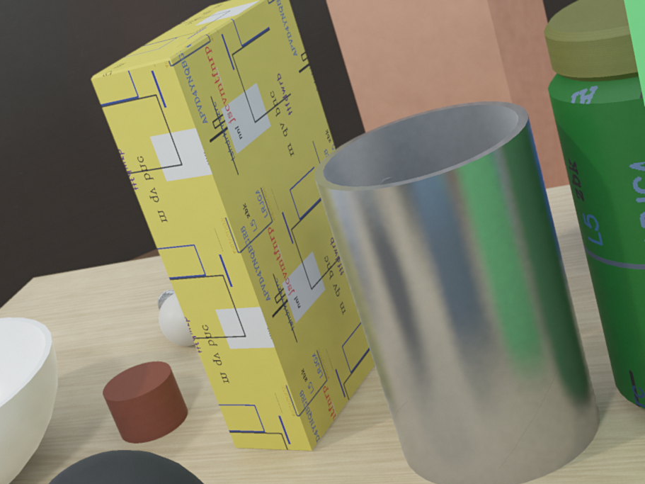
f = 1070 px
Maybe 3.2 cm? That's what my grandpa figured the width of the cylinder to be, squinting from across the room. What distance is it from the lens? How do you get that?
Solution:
Physical size ≈ 3.1 cm
Opposite edges: (113, 416), (178, 388)
Size in the image = sqrt((178 - 113)^2 + (416 - 388)^2) = 71 px
Depth = focal length * physical size / size in the image = 1070 * 3.1 / 71 = 46.7 cm
